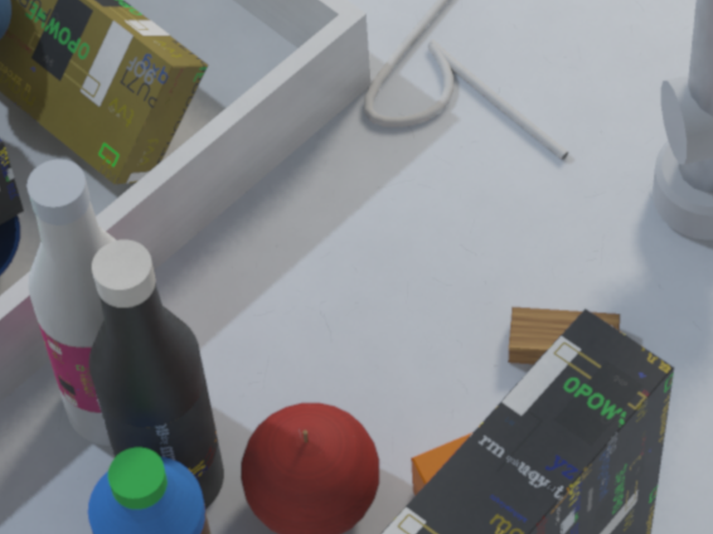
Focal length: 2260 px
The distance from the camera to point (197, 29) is 152.1 cm.
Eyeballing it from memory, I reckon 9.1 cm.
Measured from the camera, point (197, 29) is 152.1 cm away.
